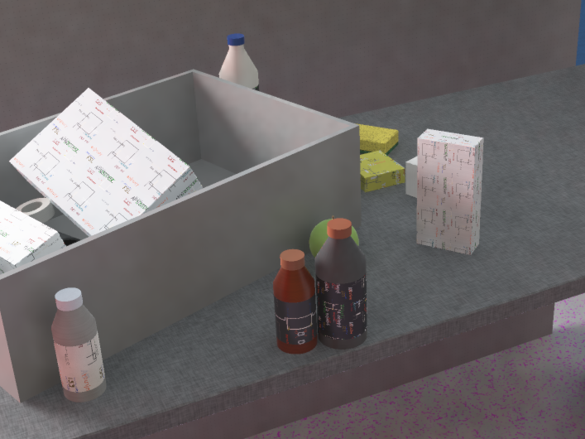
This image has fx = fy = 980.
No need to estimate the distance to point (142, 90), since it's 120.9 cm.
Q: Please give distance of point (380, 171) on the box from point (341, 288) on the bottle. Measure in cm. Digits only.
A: 35.1
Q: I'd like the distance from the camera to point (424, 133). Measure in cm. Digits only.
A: 103.3
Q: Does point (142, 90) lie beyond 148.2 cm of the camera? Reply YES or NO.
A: NO
